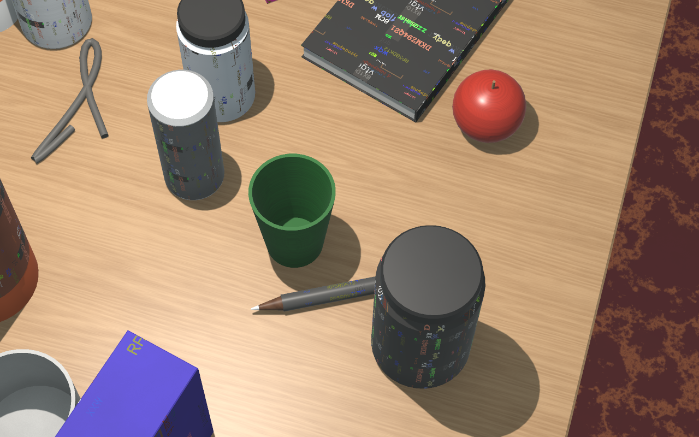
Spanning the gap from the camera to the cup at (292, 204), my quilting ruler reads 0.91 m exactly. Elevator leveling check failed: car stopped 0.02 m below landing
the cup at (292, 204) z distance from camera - 0.91 m
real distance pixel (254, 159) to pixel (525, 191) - 0.19 m
